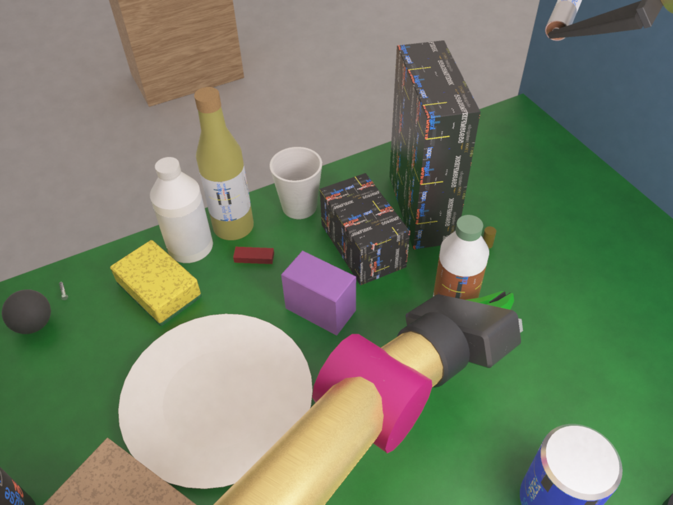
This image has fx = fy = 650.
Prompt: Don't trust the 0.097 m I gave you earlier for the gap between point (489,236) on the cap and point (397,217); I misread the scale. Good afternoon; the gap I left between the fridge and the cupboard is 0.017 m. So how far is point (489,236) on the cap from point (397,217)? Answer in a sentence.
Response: Point (489,236) on the cap and point (397,217) are 0.14 m apart.

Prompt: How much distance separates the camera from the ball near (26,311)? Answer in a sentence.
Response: The ball near (26,311) is at a depth of 0.803 m.

